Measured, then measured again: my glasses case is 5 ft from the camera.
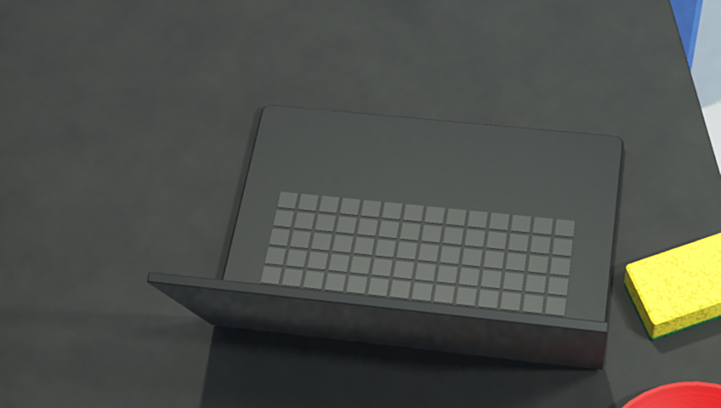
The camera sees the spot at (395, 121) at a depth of 5 ft.
